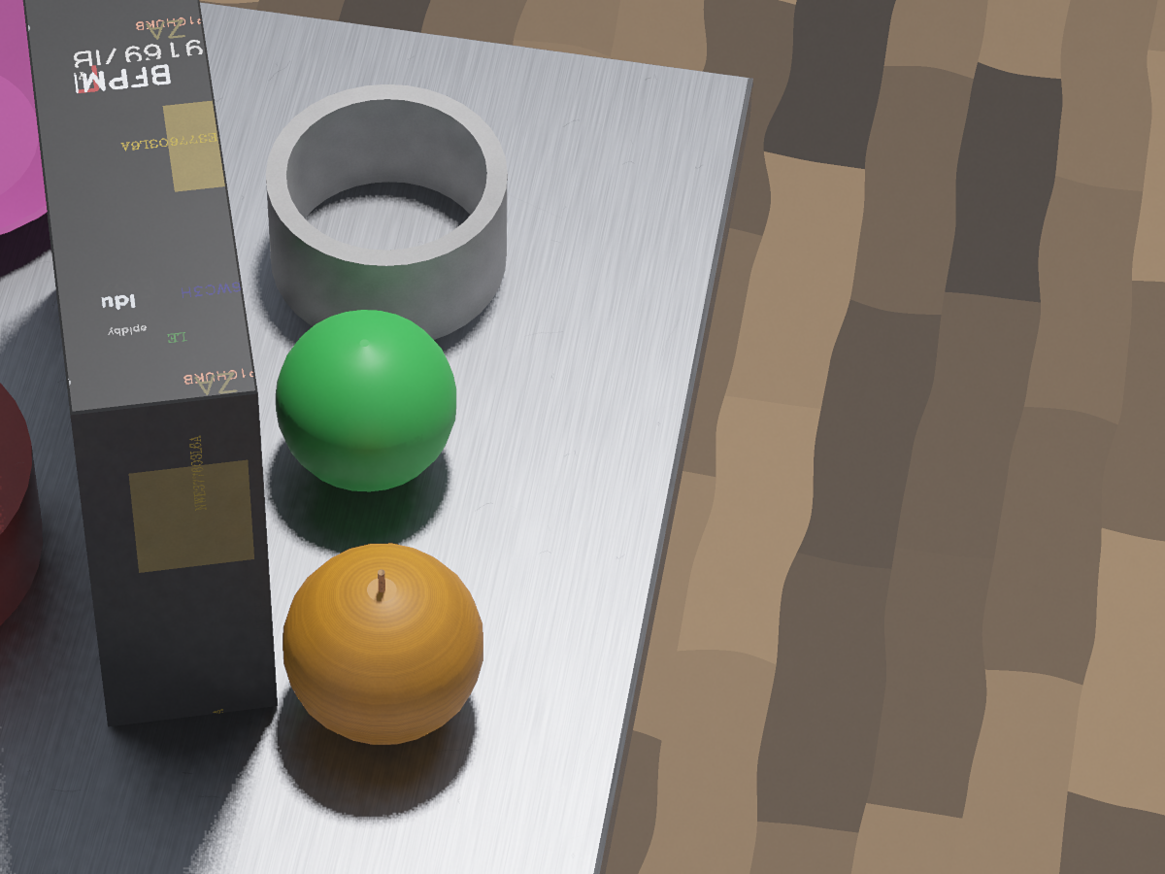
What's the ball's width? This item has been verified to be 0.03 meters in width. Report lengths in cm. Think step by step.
Real span = 3.0 cm, as given
No estimate is needed, so the answer is 3.0 cm.
